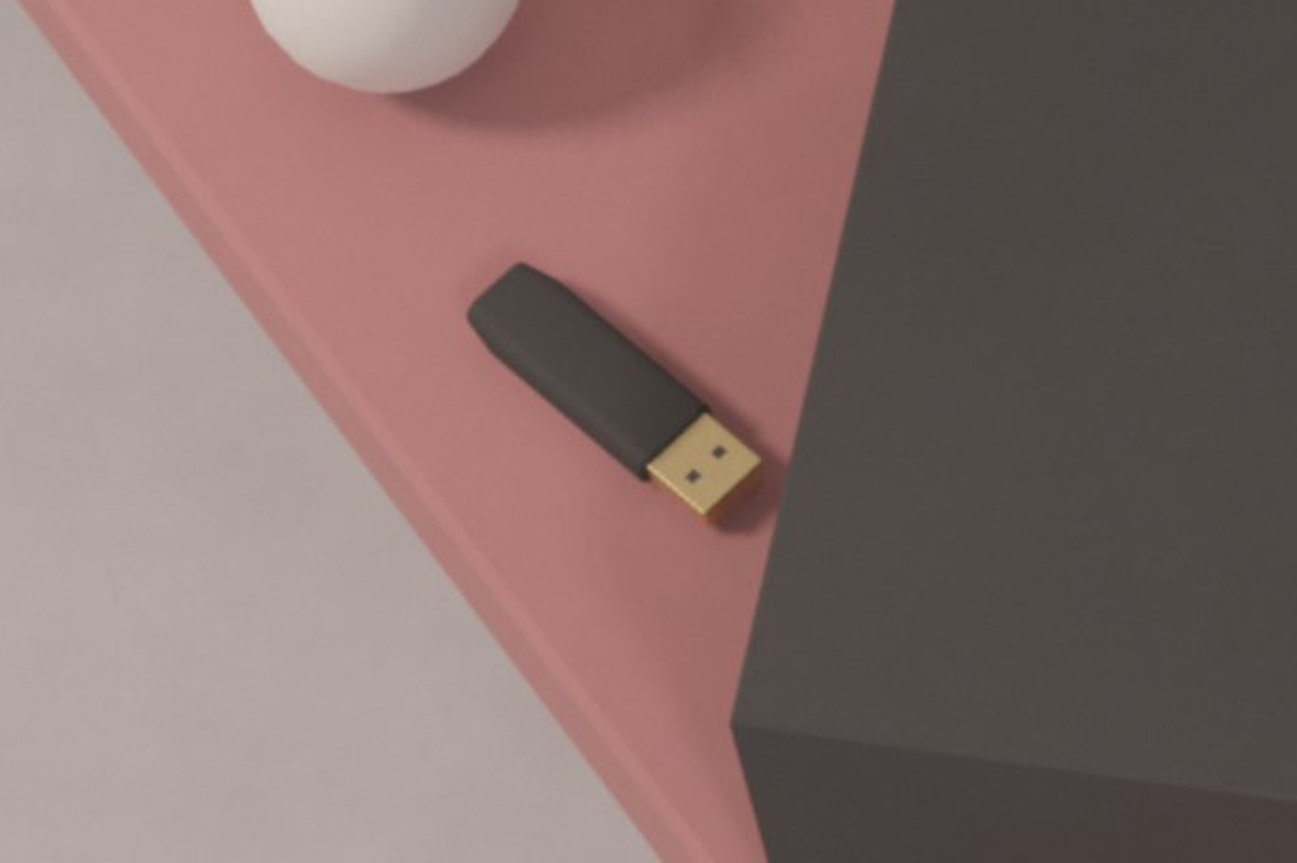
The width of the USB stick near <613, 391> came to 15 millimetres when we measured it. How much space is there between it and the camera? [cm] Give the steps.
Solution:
Physical size ≈ 1.5 cm (from the question)
Endpoints: (583, 430), (647, 355)
Size in pixels = √((647 - 583)² + (430 - 355)²) = 99 px
Focal length ≈ 5600 px
Distance from the camera = focal length × physical size / size in pixels = 5600 × 1.5 / 99 = 84.8 cm
